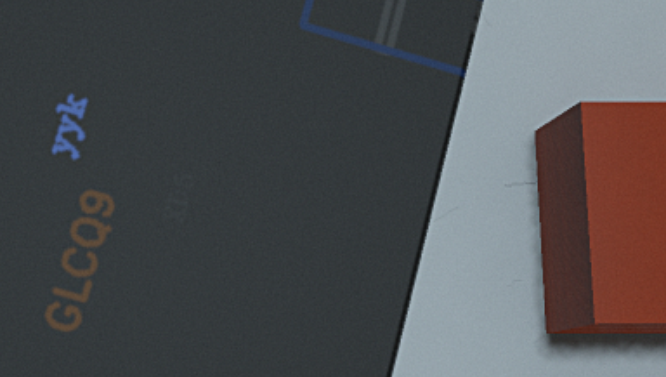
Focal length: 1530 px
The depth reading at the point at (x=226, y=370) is 179 millimeters.
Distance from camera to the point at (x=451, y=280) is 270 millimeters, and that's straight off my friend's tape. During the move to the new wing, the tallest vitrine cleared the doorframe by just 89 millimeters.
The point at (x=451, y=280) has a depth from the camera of 270 millimeters.
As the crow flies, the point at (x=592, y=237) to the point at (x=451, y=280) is 30 millimeters.
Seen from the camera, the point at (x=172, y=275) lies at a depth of 182 millimeters.
